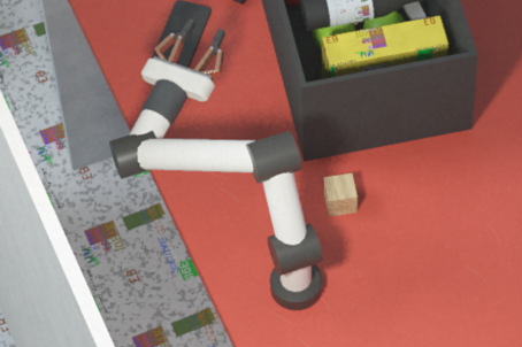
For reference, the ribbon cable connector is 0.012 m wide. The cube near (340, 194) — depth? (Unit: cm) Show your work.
Physical size: about 5.0 cm
Edges: (326, 197), (355, 192)
Size in pixels = sqrt((355 - 326)^2 + (197 - 192)^2) = 29 px
Focal length: about 2220 px
Depth = focal length * physical size / size in pixels = 2220 * 5.0 / 29 = 382.8 cm
